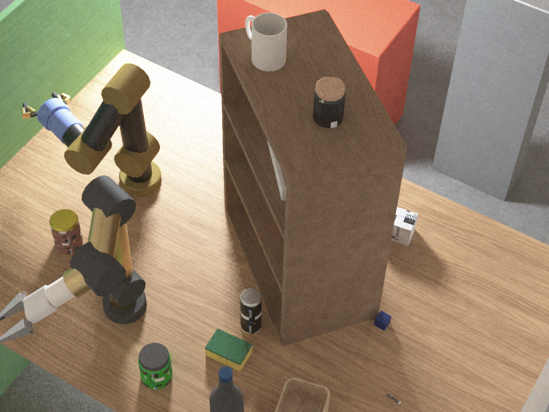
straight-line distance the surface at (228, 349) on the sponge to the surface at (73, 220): 0.53 metres
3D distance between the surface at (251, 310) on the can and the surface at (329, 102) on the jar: 0.64 metres
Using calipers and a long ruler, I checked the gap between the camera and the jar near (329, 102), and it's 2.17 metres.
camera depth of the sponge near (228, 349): 2.6 metres
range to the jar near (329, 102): 2.17 metres
